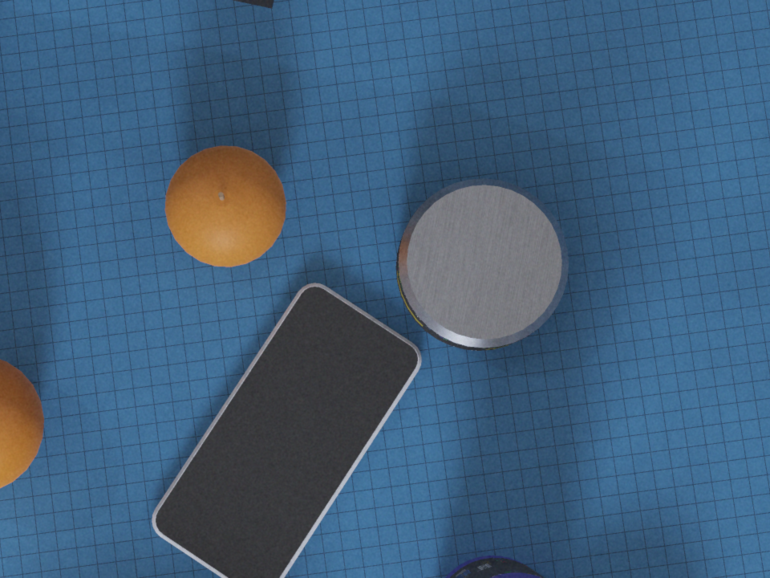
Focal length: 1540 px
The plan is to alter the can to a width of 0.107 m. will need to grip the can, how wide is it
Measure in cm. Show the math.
Depth ≈ 76.5 cm
Edge pixels: (420, 326), (542, 203)
Size in pixels = √((542 − 420)² + (326 − 203)²) = 173 px
Real size = depth × size in pixels / focal length = 76.5 × 173 / 1540 = 8.6 cm
